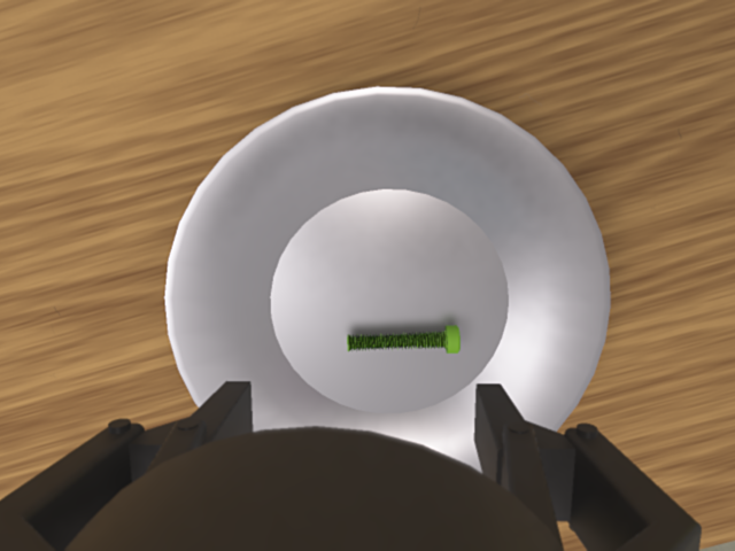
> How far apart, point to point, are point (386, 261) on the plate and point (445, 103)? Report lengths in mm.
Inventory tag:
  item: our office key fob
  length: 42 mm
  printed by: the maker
About 70 mm apart.
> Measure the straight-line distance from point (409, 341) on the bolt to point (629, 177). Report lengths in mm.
About 118 mm, straight-line.
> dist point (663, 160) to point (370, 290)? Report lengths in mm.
Roughly 137 mm in a straight line.
